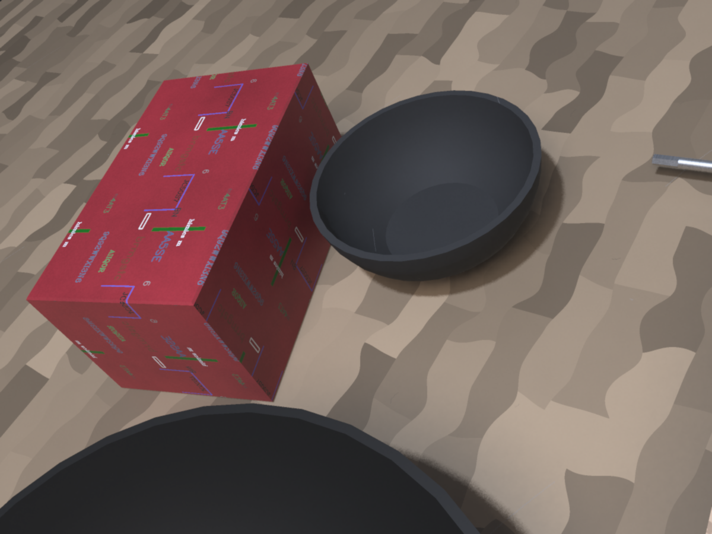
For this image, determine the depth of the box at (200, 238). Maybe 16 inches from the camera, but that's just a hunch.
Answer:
Roughly 11 inches from the viewpoint.
